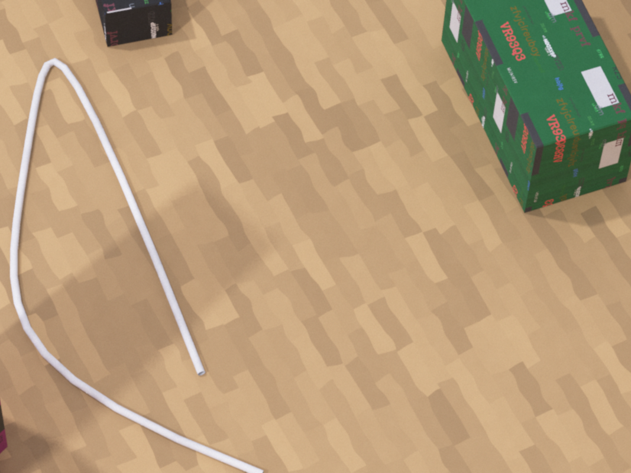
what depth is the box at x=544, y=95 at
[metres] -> approximately 1.56 meters
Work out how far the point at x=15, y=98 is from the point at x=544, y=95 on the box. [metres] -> approximately 0.33 meters
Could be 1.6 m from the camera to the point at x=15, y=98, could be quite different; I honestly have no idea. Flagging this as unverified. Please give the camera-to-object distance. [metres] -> approximately 1.64 meters
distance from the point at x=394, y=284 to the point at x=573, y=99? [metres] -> approximately 0.15 meters
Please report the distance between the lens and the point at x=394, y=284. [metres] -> approximately 1.58 meters
